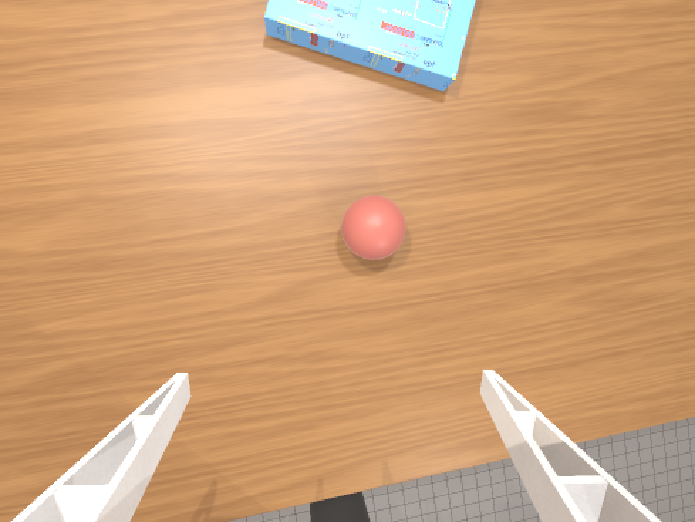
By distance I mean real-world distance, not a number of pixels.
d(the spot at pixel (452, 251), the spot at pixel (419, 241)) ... 4 centimeters.
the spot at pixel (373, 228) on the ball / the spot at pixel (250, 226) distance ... 14 centimeters.
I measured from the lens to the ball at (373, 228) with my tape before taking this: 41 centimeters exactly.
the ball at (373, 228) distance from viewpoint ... 41 centimeters.
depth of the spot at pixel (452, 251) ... 49 centimeters.
